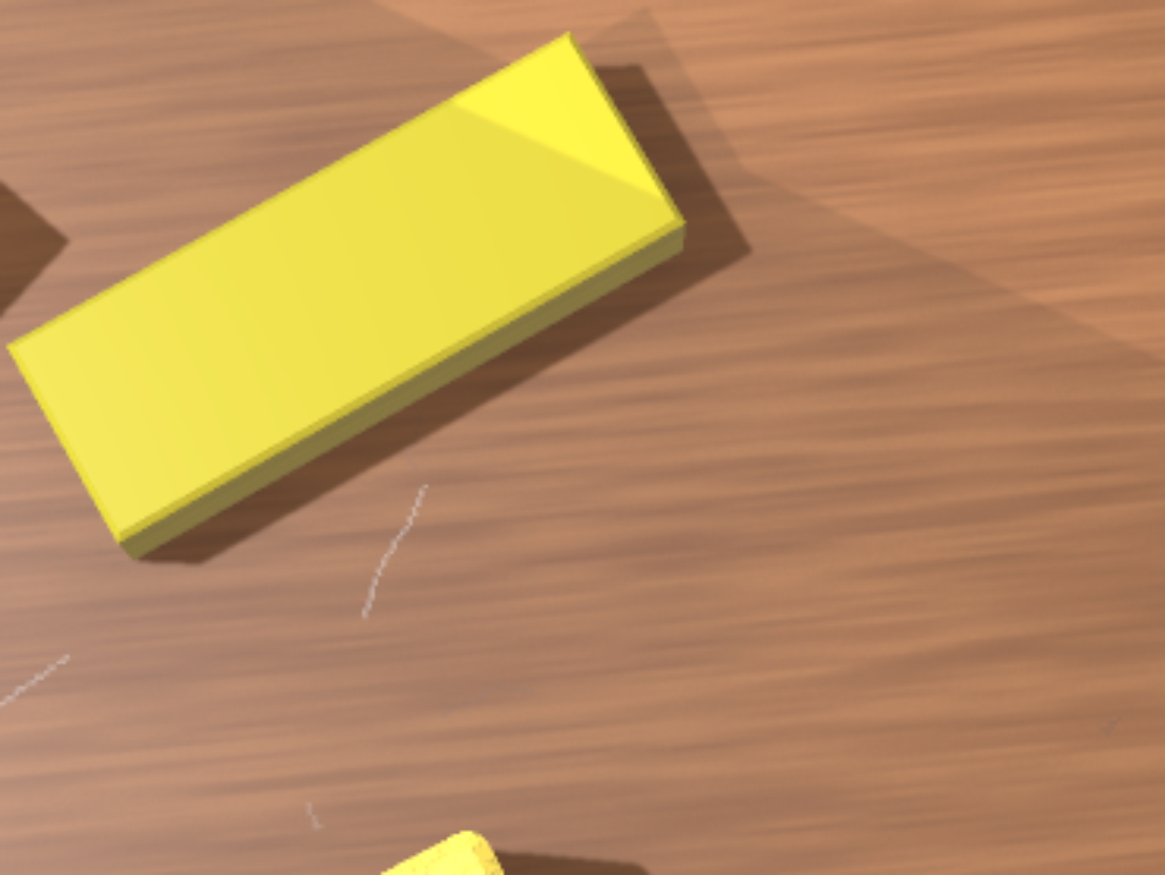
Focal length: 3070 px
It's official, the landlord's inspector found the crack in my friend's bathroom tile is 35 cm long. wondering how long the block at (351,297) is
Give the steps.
Distance ≈ 39.6 cm
Endpoints: (70, 452), (630, 138)
Apparent size = √((630 - 70)² + (452 - 138)²) = 642 px
Real size = distance × apparent size / focal length = 39.6 × 642 / 3070 = 8.3 cm
